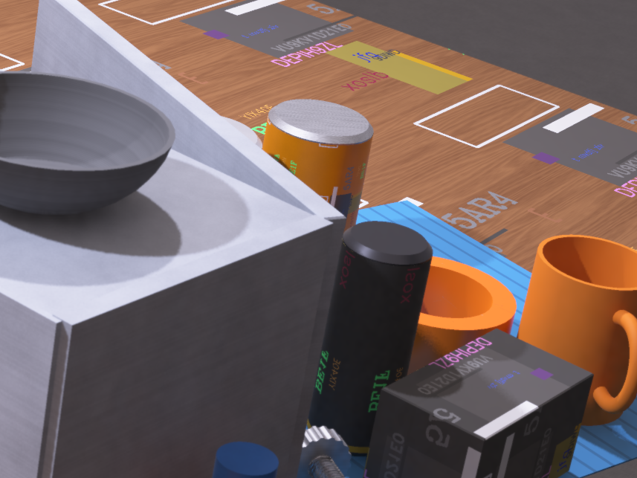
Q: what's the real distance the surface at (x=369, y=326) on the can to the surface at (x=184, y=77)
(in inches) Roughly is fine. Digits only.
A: 25
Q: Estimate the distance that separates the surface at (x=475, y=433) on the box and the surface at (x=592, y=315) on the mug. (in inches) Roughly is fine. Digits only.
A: 7
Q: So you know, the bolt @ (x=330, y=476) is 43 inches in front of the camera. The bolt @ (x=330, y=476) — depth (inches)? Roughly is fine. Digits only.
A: 43
